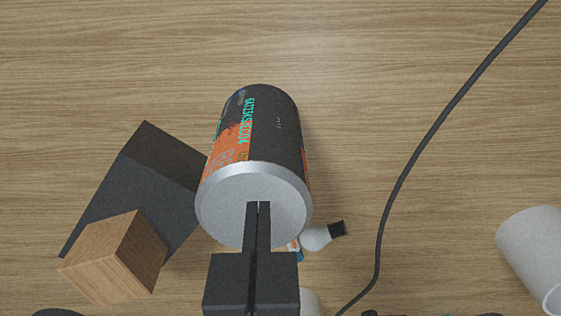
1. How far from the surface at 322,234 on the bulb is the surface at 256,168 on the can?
Around 18.7cm, point to point.
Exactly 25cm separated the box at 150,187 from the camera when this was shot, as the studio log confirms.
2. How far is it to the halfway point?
Going by the figure you gave, it's 12.5cm.
